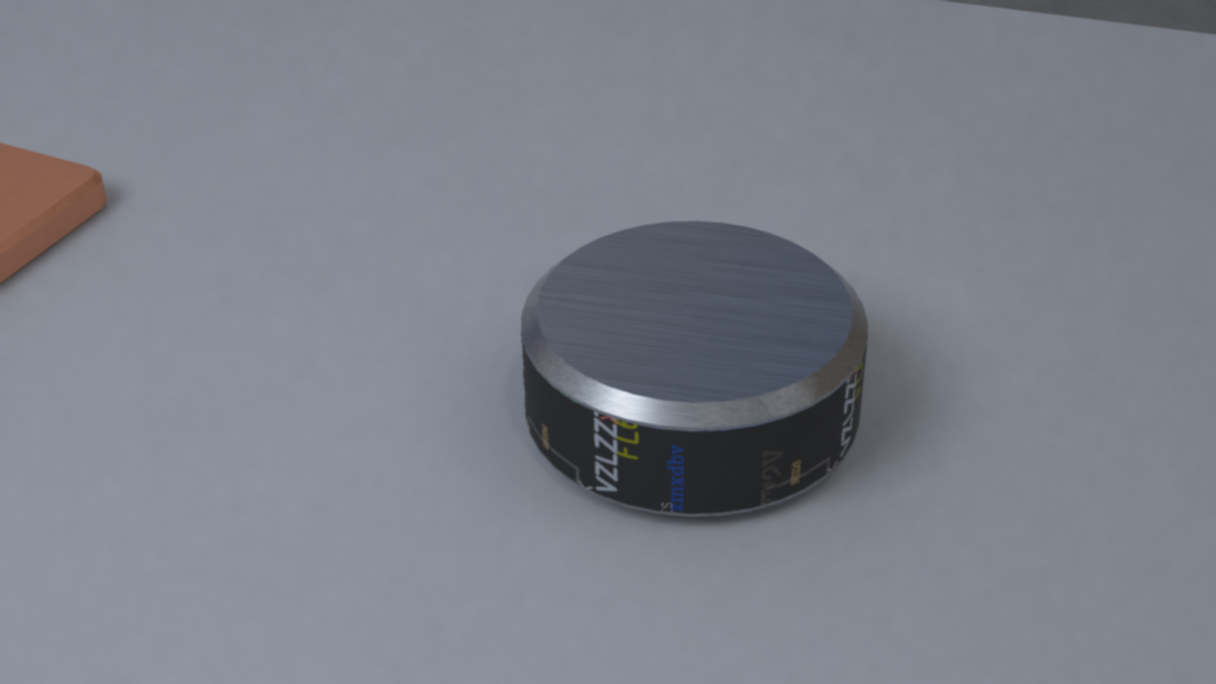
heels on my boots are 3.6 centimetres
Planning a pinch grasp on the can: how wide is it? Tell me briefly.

The can: about 8.1 centimetres.

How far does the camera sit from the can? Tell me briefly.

Roughly 38.7 centimetres.

